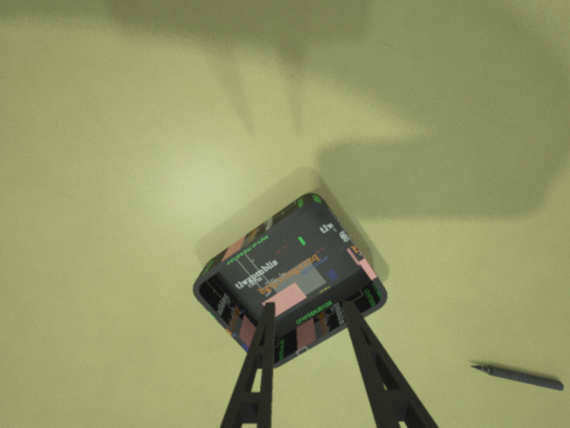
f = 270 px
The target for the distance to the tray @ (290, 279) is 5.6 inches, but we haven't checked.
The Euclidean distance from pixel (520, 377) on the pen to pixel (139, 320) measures 14 inches.
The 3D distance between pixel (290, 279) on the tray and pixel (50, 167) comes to 8.2 inches.
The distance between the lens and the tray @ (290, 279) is 8.9 inches.
